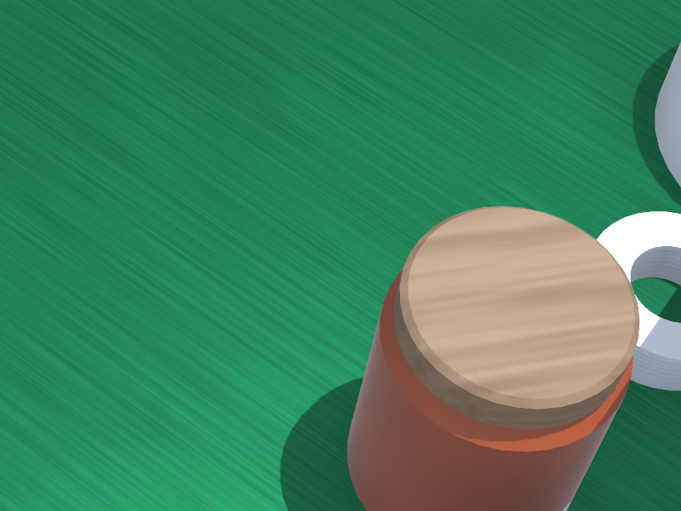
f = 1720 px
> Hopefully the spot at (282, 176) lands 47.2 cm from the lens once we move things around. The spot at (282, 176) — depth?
61.9 cm.
